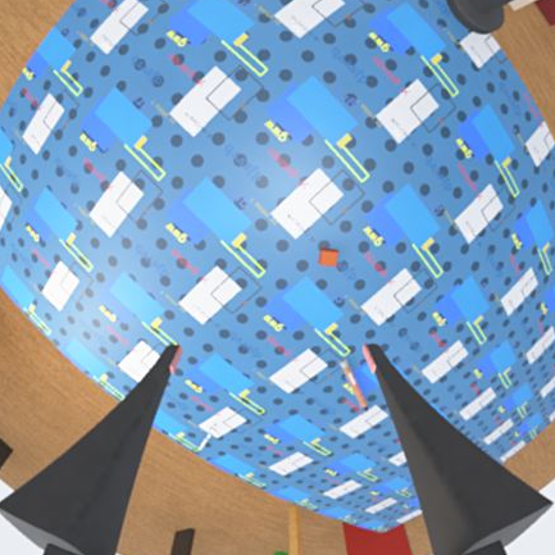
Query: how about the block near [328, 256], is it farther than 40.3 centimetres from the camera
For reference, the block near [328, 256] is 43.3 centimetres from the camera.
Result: yes
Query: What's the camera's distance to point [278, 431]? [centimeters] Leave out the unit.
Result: 58.3
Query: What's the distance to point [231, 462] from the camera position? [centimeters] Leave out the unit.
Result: 62.7
